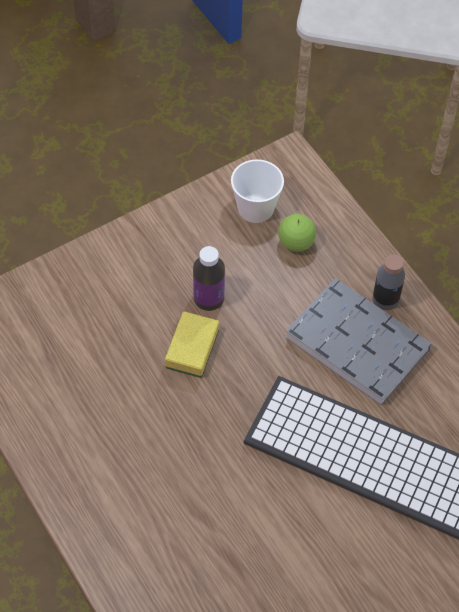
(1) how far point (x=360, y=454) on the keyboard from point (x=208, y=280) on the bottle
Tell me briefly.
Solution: Estimated: 0.37 metres.
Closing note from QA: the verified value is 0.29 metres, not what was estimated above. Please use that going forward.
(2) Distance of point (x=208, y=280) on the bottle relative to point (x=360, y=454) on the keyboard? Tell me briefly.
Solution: According to the information above, 0.29 metres.
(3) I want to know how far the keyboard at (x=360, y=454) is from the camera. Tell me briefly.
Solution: Depth: 1.6 metres.
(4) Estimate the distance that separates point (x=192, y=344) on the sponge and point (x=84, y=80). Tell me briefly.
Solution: Straight line: 1.35 metres.
